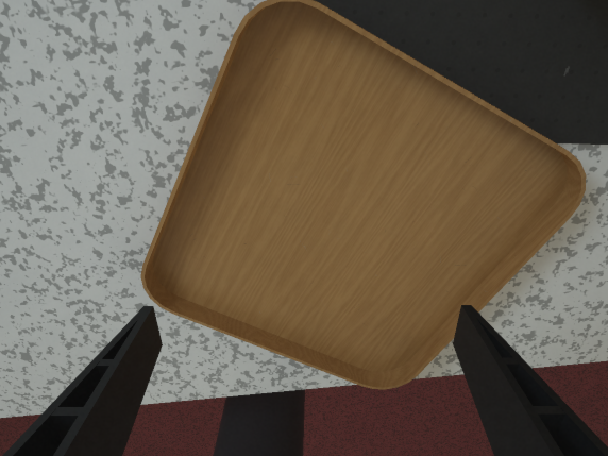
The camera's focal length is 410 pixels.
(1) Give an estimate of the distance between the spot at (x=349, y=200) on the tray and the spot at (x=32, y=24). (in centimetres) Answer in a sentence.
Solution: That's roughly 17.1 cm.
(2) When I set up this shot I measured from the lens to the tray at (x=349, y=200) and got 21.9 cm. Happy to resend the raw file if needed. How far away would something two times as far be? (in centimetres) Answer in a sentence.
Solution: That would be 43.8 cm.
